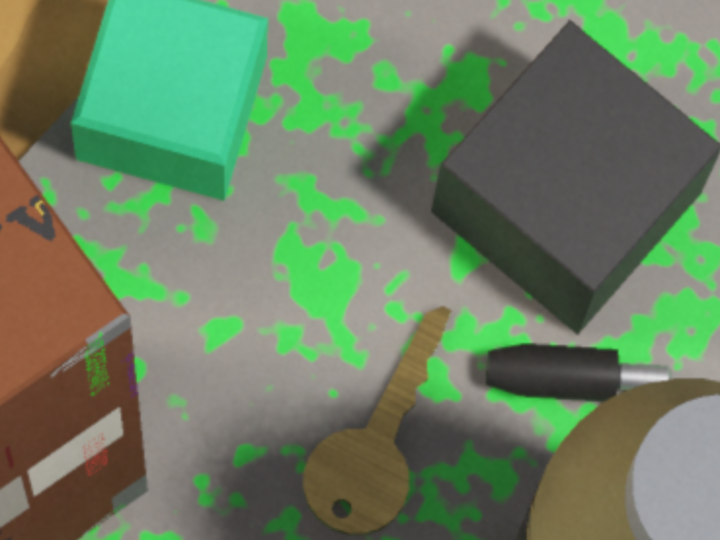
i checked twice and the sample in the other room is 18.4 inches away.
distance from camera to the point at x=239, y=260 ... 32.8 inches
